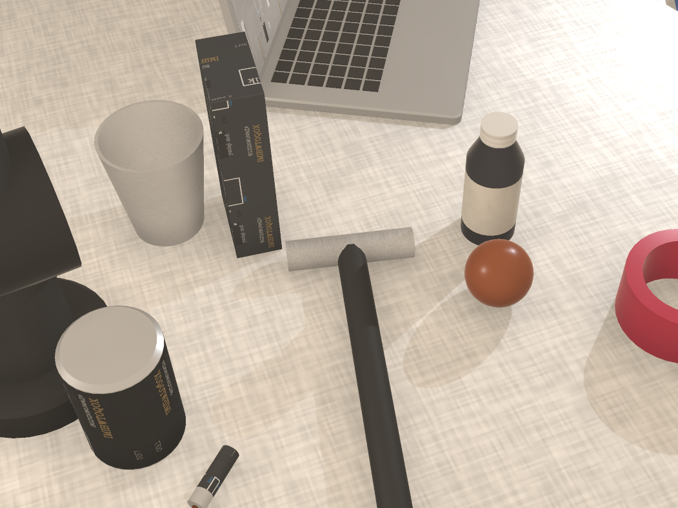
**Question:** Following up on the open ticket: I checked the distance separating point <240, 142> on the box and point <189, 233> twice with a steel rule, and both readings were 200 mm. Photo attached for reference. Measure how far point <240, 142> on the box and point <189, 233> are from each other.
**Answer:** 200 mm

